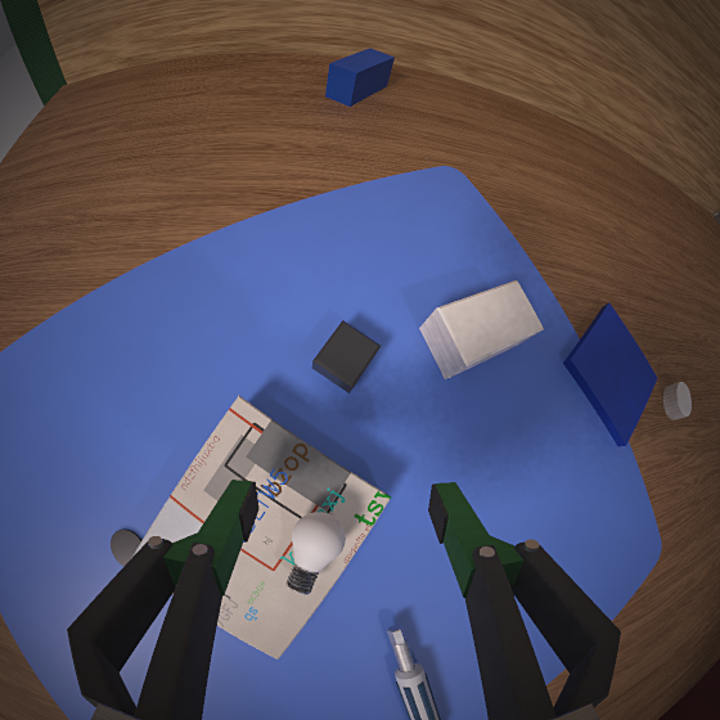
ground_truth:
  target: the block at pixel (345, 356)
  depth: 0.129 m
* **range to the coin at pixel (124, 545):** 0.102 m
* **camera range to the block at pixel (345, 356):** 0.129 m
